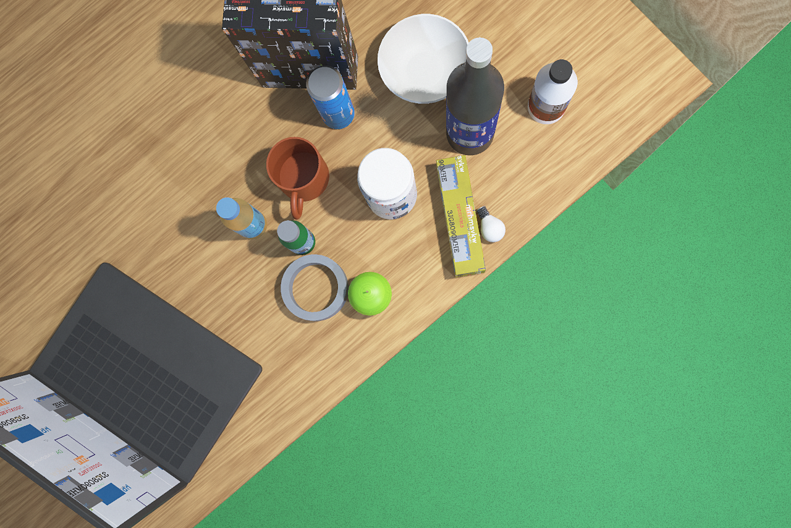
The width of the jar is 7.7 centimetres.
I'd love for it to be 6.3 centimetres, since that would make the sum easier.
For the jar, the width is 7.7 centimetres.
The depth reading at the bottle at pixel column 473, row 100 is 87.6 centimetres.
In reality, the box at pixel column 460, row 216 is 4.5 centimetres wide.
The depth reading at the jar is 95 centimetres.
